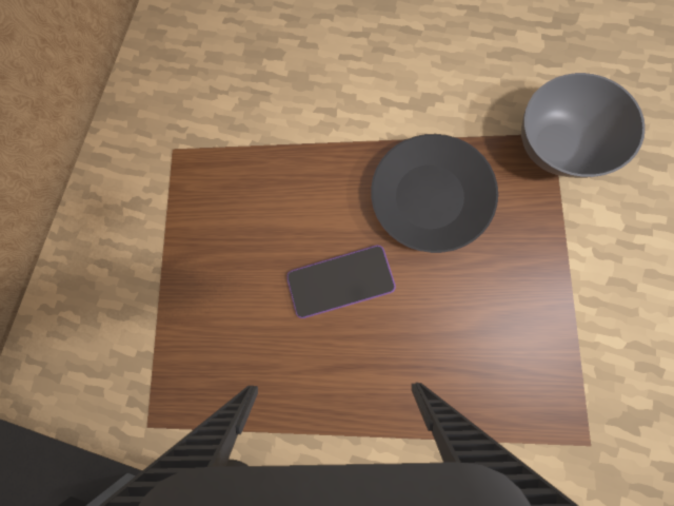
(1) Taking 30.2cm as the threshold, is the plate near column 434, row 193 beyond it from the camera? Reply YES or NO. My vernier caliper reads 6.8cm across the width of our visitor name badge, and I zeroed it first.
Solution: YES
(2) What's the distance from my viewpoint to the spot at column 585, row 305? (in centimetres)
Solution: 37cm
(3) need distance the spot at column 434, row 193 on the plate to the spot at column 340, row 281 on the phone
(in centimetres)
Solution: 19.2cm
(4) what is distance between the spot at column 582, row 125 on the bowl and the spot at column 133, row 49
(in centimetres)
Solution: 75.6cm
